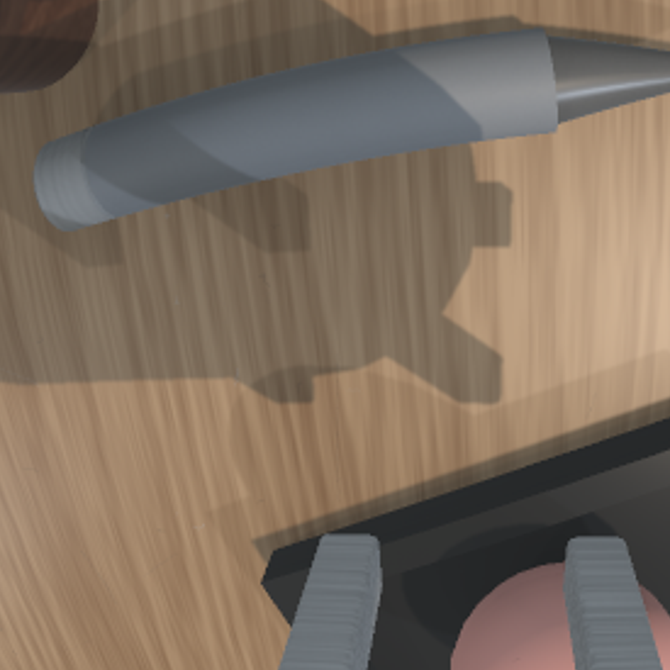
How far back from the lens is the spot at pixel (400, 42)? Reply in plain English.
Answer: That's 121 mm.
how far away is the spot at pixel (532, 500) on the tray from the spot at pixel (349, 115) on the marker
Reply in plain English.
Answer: 79 mm or so.
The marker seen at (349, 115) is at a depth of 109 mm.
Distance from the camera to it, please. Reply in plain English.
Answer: Based on your figure, 109 mm.
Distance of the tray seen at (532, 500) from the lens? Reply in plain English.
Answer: The depth is 131 mm.
